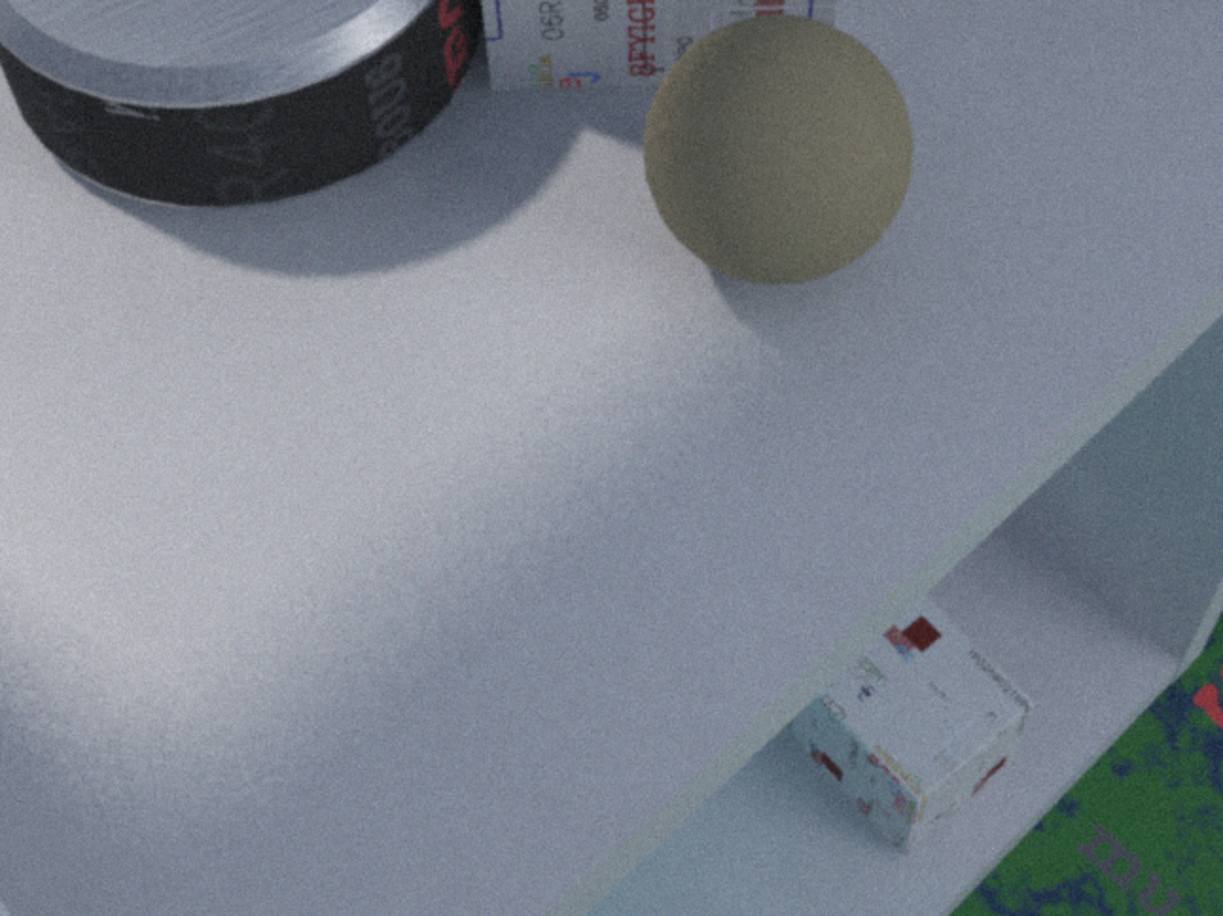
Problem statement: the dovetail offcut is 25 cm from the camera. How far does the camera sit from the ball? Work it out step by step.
True size ~ 4.1 cm
Edges: (657, 209), (897, 89)
Size in pixels = sqrt((897 - 657)**2 + (209 - 89)**2) = 268 px
Focal length ~ 1950 px
Depth = focal length * true size / size in pixels = 1950 * 4.1 / 268 = 29.8 cm
